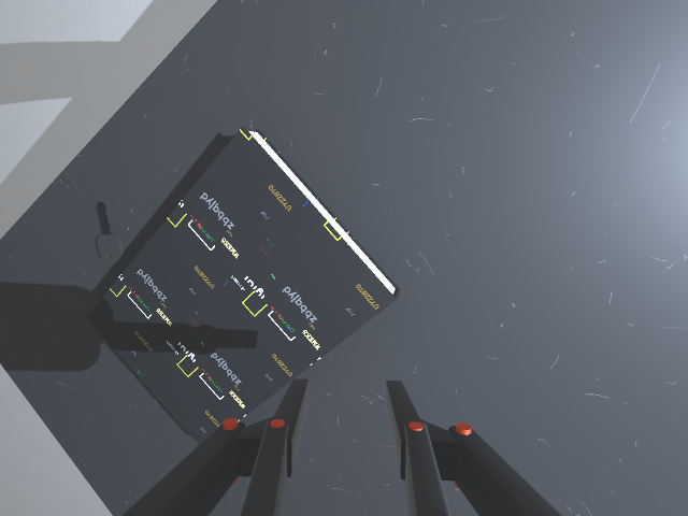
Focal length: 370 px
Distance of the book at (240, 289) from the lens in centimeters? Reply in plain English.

Along the camera's viewing axis, the book at (240, 289) is 25.5 centimetres out.

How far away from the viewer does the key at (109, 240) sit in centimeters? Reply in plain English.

In camera coordinates, the key at (109, 240) has a depth of 29.6 centimetres.

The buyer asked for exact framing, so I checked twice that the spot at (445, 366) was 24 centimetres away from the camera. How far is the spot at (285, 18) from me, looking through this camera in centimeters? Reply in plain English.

In camera coordinates, the spot at (285, 18) has a depth of 21.5 centimetres.

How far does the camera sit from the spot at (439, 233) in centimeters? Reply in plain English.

The distance between the lens and the spot at (439, 233) is 22.1 centimetres.

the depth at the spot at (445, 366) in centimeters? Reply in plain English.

The spot at (445, 366) sits 24 centimetres from the camera.

